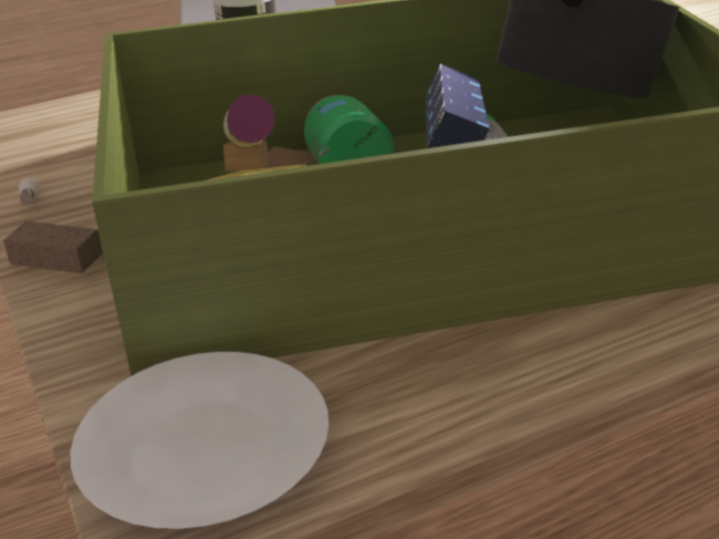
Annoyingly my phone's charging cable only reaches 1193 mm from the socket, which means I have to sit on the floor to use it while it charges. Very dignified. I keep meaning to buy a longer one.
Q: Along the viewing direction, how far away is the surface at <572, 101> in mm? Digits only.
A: 1207
